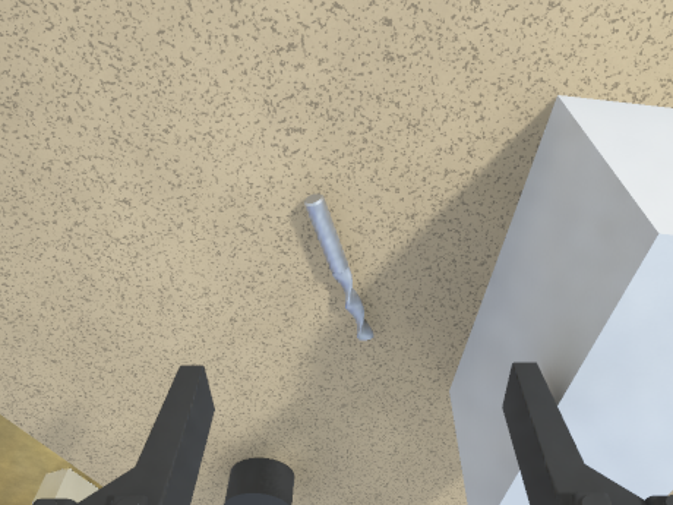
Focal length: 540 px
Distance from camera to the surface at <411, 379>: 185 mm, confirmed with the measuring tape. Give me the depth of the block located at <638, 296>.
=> 87 mm
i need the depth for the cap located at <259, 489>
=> 208 mm
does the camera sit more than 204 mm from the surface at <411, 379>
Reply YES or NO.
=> NO
